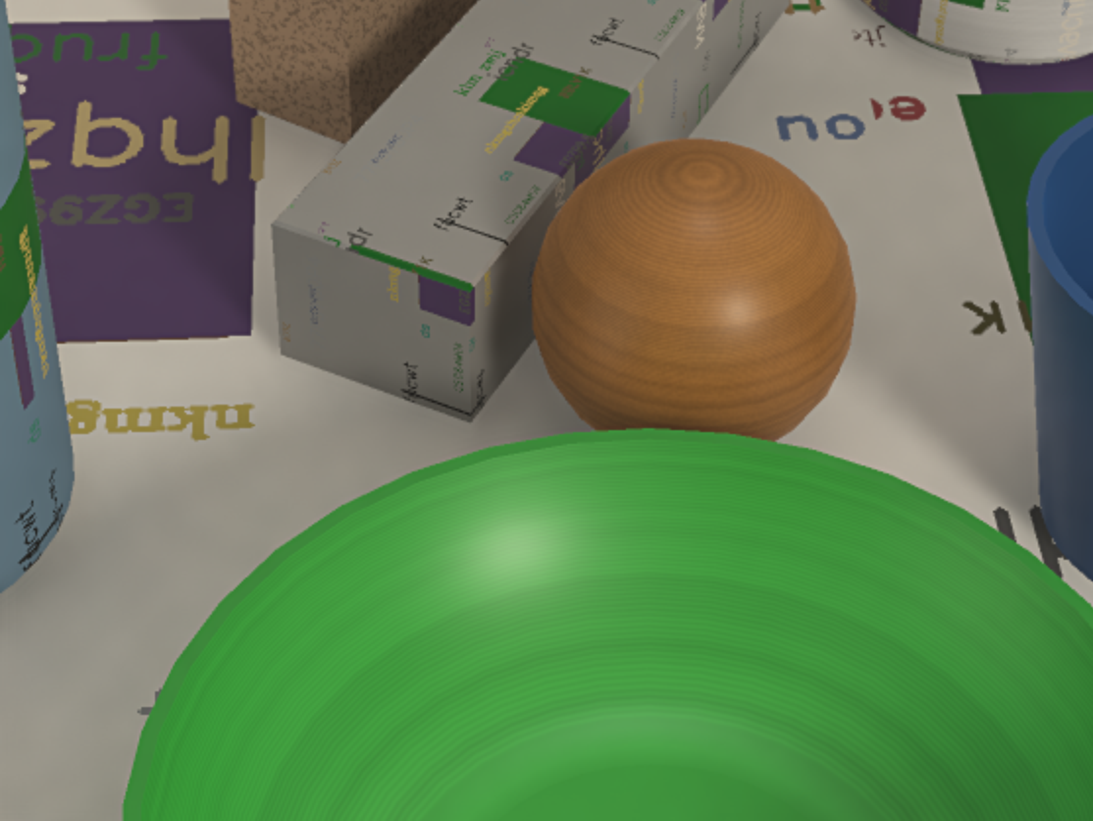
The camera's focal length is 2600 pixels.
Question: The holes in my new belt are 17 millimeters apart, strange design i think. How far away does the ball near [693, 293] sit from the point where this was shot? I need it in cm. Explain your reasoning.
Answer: True size ≈ 6.5 cm
Edges: (532, 278), (855, 297)
Size in pixels = √((855 − 532)² + (297 − 278)²) = 324 px
Depth = focal length × true size ÷ size in pixels = 2600 × 6.5 ÷ 324 = 52.2 cm
